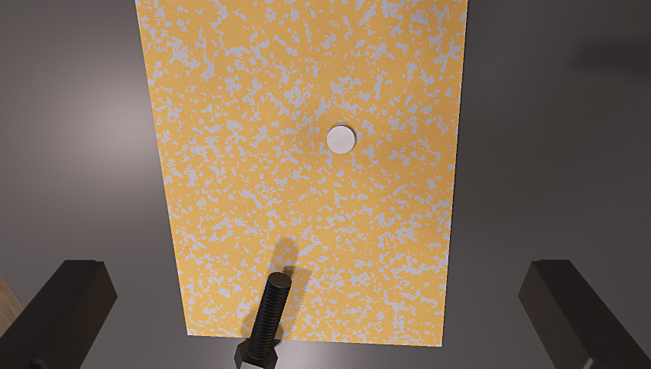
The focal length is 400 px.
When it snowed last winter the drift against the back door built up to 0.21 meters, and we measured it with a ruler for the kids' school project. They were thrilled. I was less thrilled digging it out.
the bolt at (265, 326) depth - 0.32 meters.
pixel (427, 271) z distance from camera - 0.32 meters.
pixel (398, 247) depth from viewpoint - 0.32 meters.
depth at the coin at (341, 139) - 0.29 meters.
